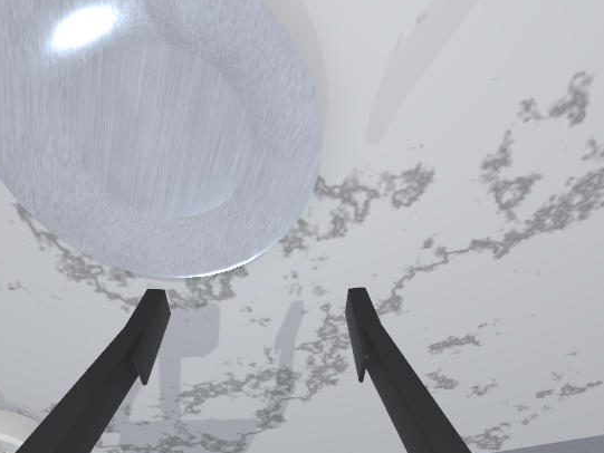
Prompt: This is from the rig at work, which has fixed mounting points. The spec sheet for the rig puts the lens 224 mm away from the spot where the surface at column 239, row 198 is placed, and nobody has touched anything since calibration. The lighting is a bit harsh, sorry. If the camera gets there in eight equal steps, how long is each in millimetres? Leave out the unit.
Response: 28

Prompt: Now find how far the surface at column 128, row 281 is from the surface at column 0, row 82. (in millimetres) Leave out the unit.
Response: 145

